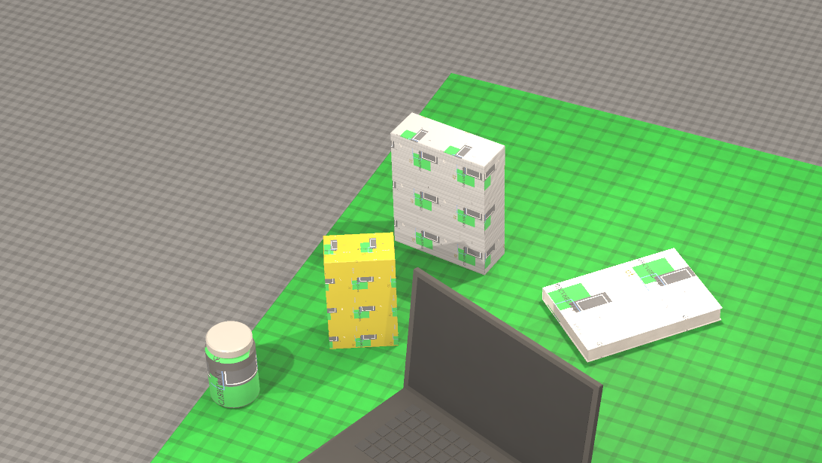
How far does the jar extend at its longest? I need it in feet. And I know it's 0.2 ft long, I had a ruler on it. 0.2 ft
